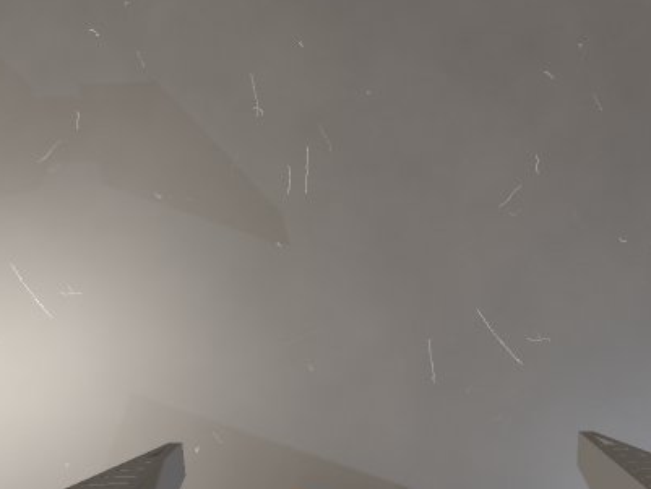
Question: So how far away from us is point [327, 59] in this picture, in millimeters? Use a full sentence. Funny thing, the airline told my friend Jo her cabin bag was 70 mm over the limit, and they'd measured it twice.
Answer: The depth of point [327, 59] is 247 mm.

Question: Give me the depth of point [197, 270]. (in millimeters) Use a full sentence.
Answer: The range from the camera to point [197, 270] is 242 mm.

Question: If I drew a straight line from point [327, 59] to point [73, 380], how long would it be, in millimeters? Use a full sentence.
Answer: Point [327, 59] and point [73, 380] are 179 mm apart.

